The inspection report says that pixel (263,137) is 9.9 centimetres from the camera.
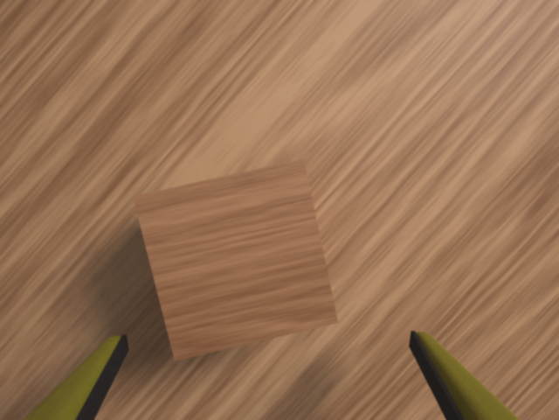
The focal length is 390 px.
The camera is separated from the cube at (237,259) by 7 centimetres.
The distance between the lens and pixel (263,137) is 9.9 centimetres.
